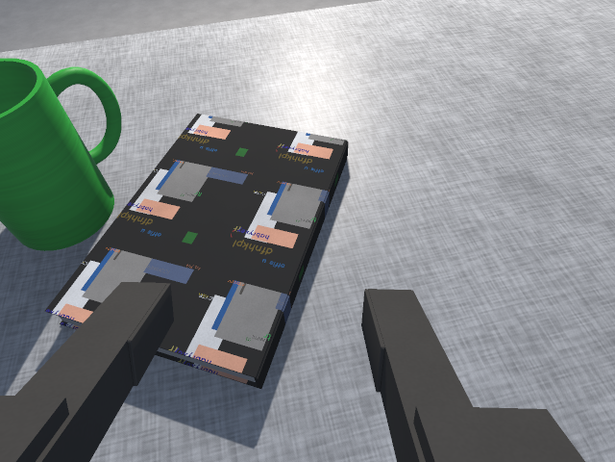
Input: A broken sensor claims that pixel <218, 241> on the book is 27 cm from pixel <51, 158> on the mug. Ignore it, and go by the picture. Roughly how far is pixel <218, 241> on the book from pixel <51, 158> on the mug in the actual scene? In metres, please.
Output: Looks like 0.101 m.
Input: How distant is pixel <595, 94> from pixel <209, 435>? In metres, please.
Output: Looks like 0.393 m.
